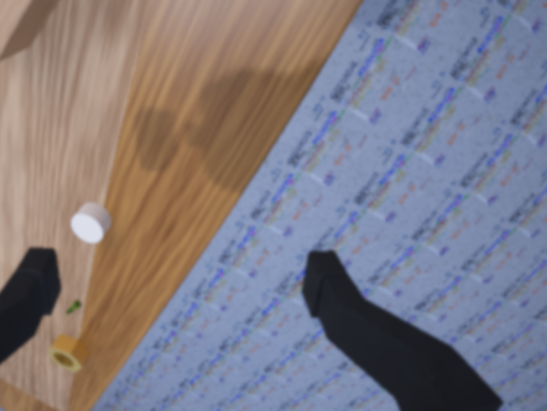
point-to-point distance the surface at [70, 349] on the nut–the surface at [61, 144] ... 19.8 cm
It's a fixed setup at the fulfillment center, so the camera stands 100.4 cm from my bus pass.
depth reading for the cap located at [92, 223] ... 23.8 cm
